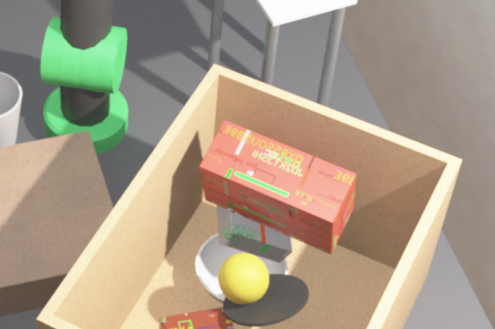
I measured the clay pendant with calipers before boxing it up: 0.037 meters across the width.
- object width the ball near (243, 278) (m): 0.05
